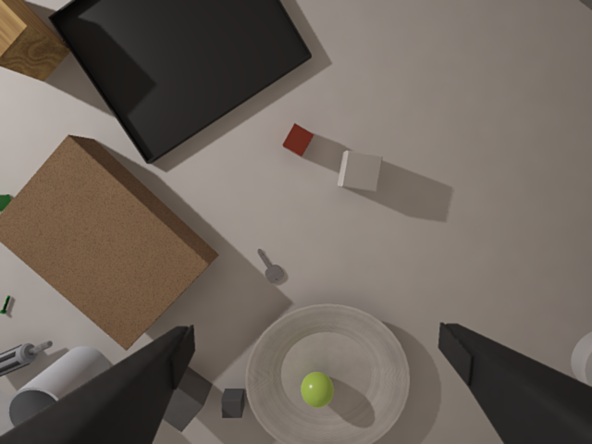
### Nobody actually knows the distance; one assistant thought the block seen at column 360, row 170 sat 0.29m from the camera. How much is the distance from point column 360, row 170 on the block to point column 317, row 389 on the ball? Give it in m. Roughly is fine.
0.28m

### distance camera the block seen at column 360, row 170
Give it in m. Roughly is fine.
0.4m

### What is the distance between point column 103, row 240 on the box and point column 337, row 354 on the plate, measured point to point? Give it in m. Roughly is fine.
0.33m

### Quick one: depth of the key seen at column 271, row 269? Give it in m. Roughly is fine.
0.46m

